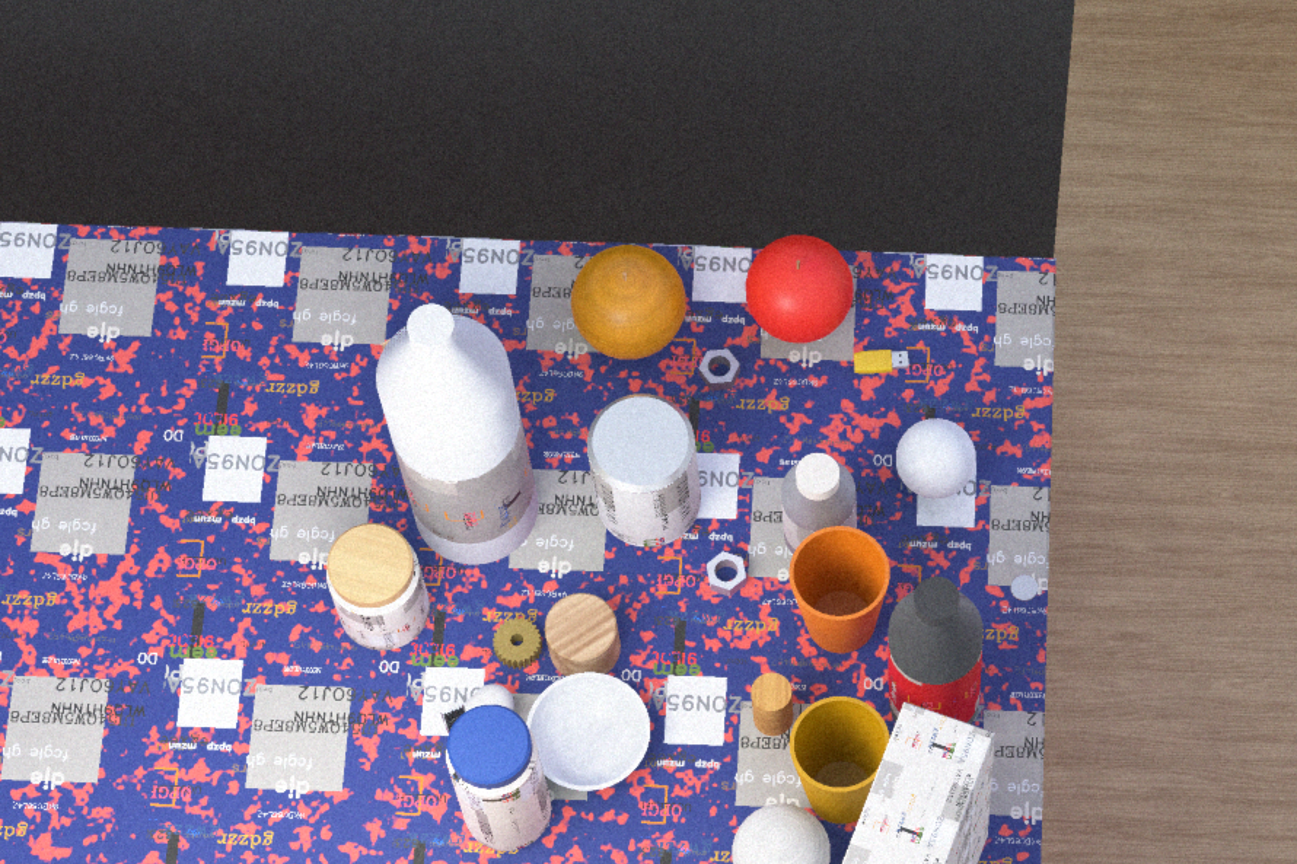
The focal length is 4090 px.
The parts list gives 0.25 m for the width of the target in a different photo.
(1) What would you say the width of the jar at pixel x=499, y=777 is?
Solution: about 0.06 m
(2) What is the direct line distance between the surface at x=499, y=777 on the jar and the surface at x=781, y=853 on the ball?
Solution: about 0.2 m
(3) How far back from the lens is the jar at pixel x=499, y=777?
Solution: about 2.68 m
